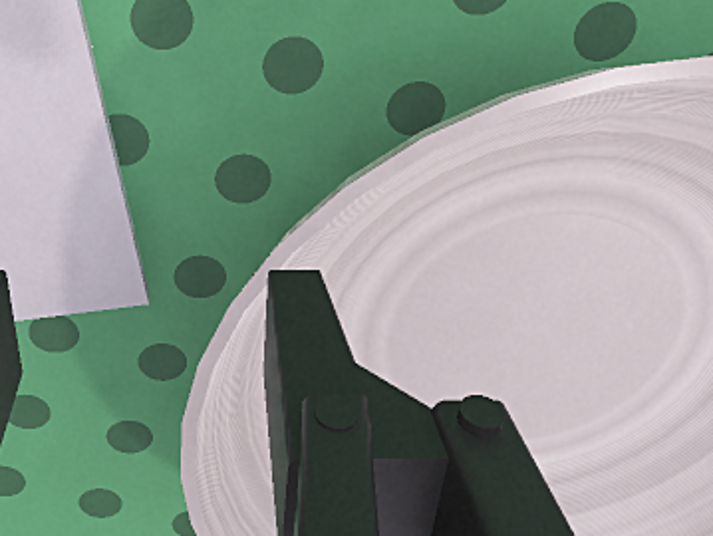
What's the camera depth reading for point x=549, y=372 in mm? Depth: 213 millimeters.
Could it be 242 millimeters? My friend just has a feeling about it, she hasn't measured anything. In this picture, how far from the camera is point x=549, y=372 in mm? 213 millimeters from the camera.
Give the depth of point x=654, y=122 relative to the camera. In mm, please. 161 millimeters, roughly.
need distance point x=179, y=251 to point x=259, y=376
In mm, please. Straight line: 34 millimeters.
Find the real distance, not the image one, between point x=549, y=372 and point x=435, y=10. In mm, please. Straight line: 102 millimeters.
